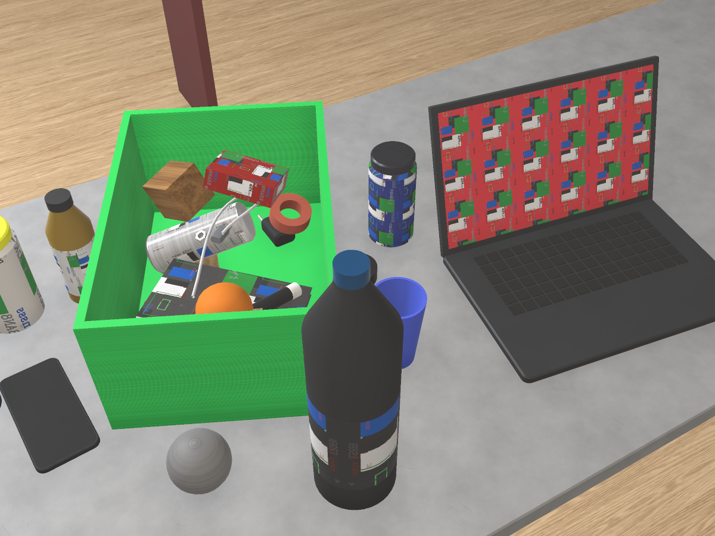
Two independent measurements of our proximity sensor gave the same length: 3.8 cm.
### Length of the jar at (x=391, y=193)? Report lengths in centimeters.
14.6 cm

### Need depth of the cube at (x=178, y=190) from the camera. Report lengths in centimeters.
99 cm

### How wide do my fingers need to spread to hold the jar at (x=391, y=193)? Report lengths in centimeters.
6.1 cm

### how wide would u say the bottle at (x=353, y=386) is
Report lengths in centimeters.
8.3 cm

